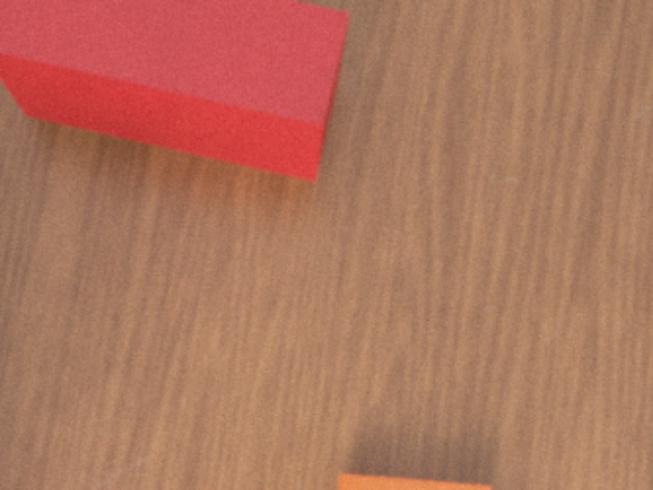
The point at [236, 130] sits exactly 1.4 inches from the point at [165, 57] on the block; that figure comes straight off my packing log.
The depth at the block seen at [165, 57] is 12.1 inches.
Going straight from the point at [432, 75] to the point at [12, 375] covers 7.9 inches.
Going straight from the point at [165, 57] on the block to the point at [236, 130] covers 1.4 inches.
